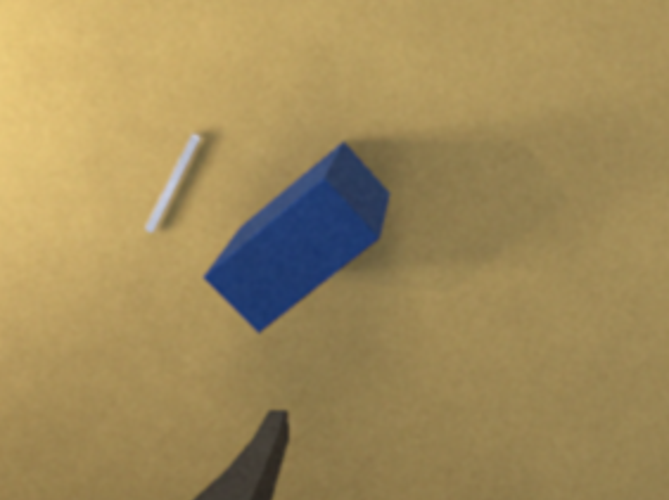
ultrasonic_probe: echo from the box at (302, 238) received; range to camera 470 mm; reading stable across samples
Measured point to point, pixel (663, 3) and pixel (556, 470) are 371 mm apart.
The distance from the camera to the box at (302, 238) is 470 mm.
